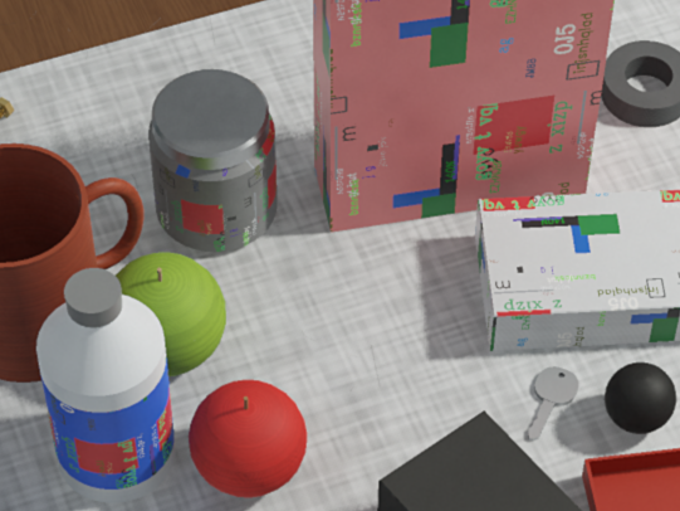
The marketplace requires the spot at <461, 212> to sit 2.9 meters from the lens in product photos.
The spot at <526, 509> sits 1.2 meters from the camera.
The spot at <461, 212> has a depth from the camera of 1.4 meters.
